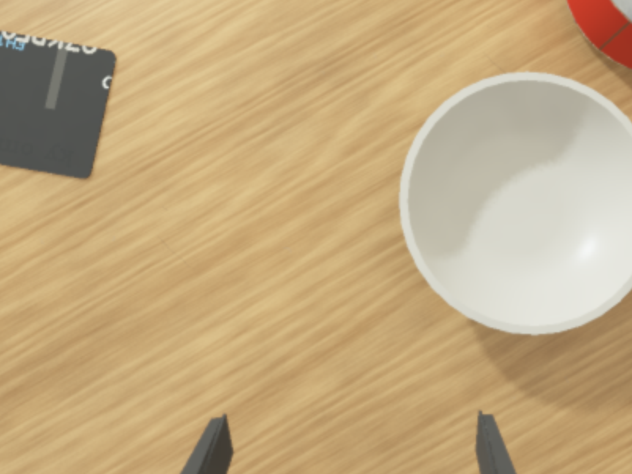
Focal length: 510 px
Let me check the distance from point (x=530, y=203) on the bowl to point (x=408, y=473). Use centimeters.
11.7 centimetres

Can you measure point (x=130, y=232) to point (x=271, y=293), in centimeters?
6.2 centimetres

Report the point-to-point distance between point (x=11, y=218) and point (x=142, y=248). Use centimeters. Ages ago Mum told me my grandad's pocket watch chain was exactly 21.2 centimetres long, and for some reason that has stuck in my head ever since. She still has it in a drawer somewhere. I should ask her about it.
5.3 centimetres

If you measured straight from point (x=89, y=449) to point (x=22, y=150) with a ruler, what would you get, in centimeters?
12.1 centimetres

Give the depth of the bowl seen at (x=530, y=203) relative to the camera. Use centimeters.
19.6 centimetres

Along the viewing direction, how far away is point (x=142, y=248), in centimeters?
21.6 centimetres

